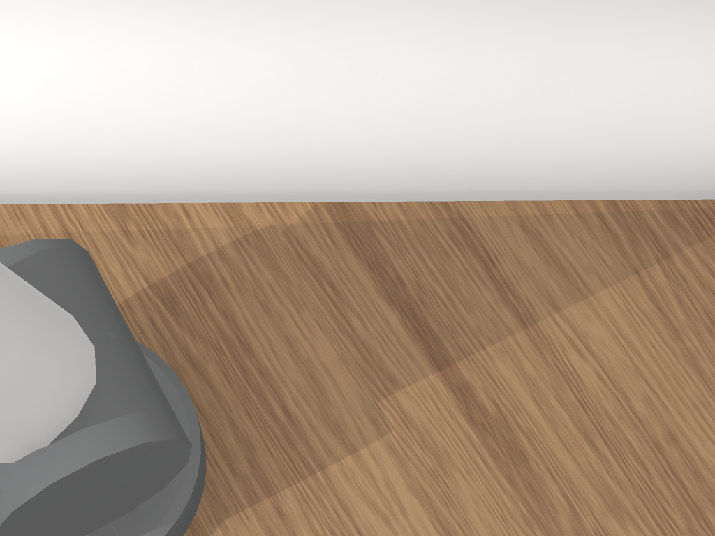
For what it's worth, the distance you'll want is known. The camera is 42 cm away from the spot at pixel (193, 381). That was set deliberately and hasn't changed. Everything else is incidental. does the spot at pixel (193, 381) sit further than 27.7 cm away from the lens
yes

